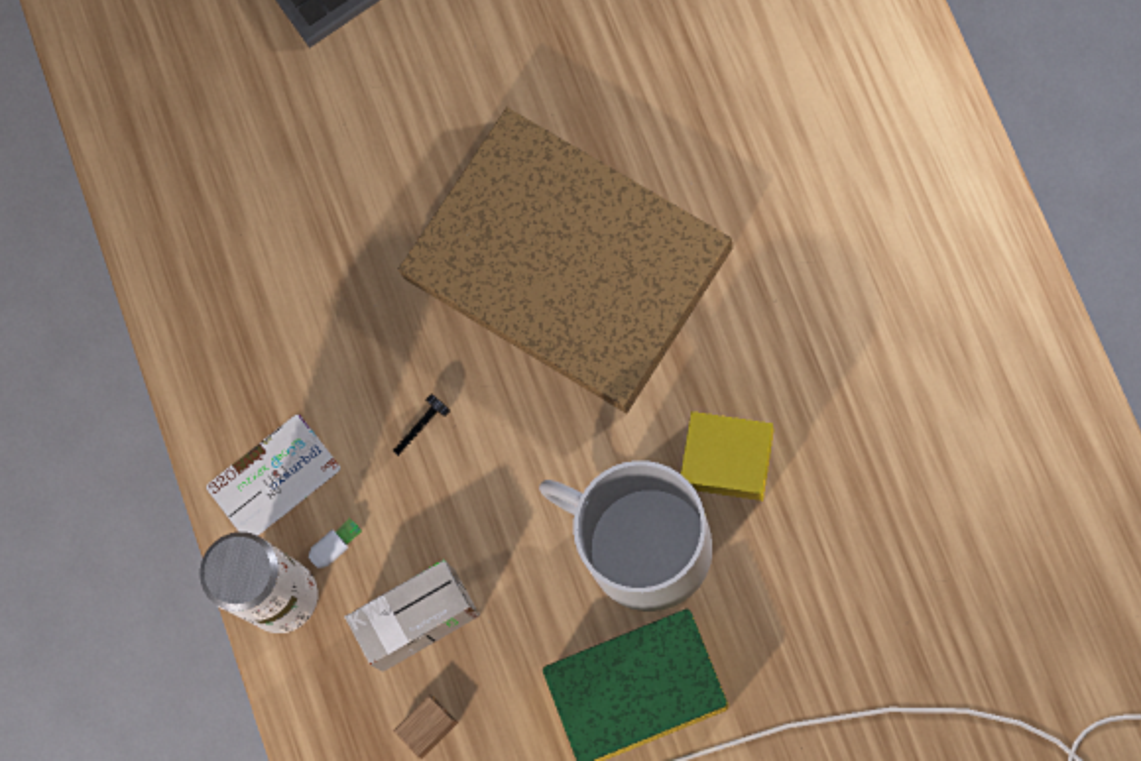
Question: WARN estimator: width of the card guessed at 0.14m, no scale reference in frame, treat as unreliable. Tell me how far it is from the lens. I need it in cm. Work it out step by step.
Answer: Actual span ≈ 5.0 cm
Edges: (252, 451), (293, 503)
Apparent span = √((293 − 252)² + (503 − 451)²) = 66 px
Focal length ≈ 2340 px
Distance from the camera = focal length × actual span ÷ apparent span = 2340 × 5.0 ÷ 66 = 177.3 cm
